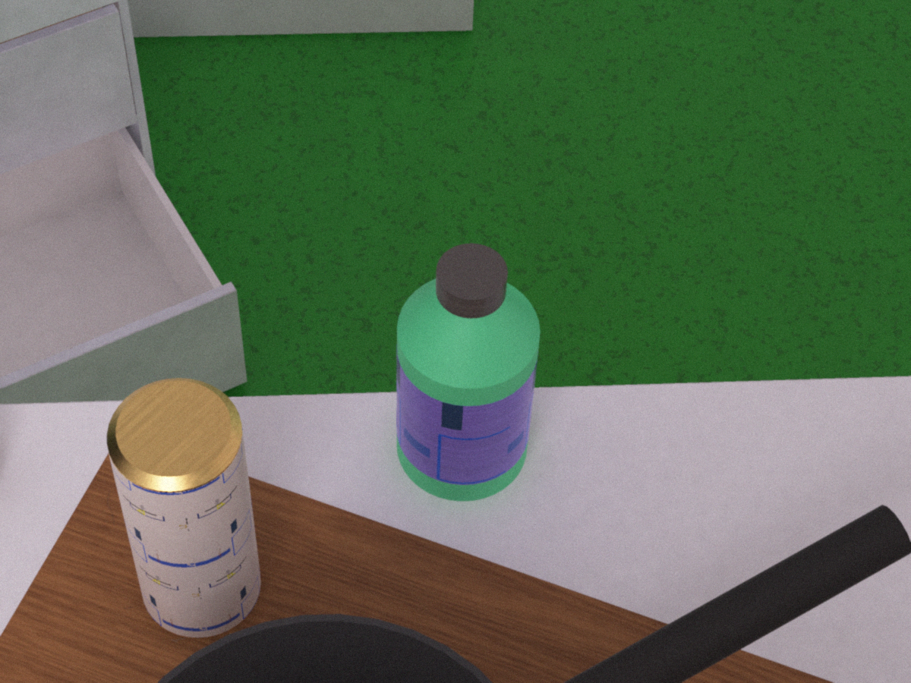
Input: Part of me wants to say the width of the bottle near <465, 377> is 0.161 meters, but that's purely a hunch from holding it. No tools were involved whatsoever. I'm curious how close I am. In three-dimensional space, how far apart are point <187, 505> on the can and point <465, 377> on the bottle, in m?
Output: ~0.136 meters
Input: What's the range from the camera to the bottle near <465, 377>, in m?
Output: ~0.778 meters
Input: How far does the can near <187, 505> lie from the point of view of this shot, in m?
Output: ~0.713 meters
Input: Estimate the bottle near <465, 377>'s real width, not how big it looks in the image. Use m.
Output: ~0.061 meters
